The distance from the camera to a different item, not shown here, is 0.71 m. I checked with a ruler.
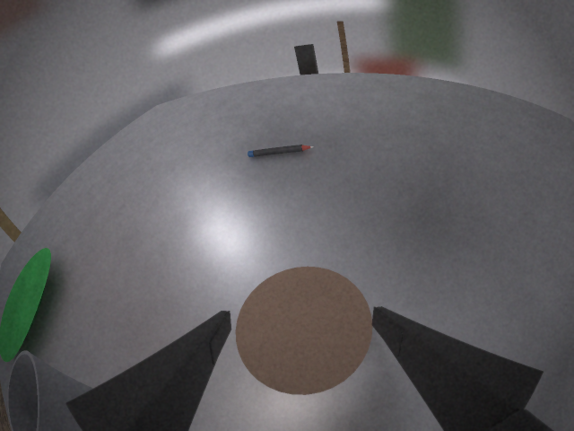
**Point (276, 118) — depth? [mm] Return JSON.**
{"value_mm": 425}

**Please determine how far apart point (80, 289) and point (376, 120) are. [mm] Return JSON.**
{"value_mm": 532}

